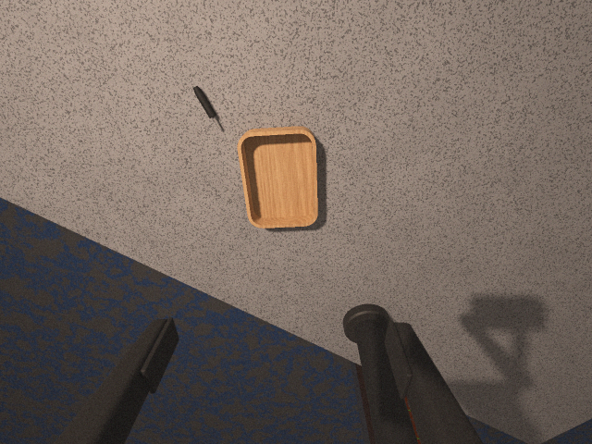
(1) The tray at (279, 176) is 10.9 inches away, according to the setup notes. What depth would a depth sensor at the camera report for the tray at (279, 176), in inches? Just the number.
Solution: 10.9
